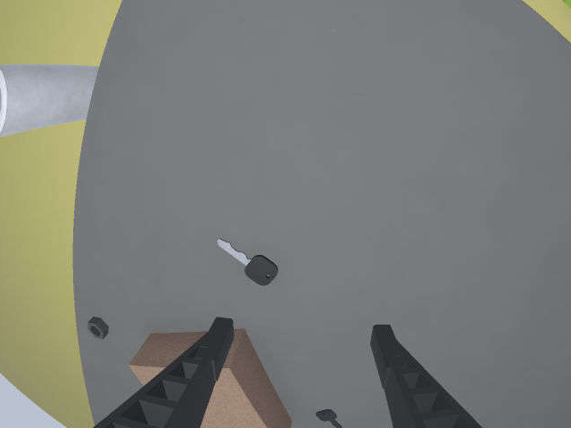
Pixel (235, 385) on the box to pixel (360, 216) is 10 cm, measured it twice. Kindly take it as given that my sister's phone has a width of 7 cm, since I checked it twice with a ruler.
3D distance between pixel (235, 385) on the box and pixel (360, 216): 10 cm.
